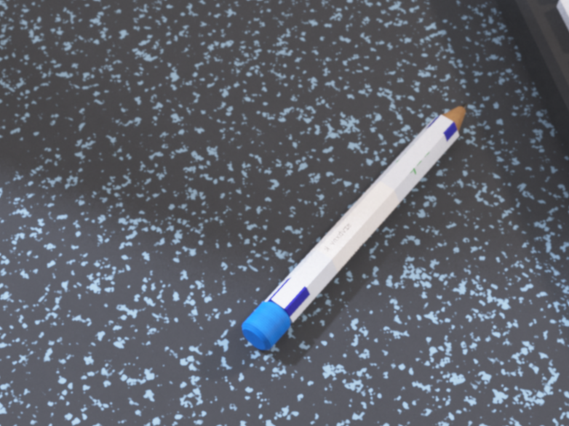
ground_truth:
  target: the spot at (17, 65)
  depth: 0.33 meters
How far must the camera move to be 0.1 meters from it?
0.23 meters.
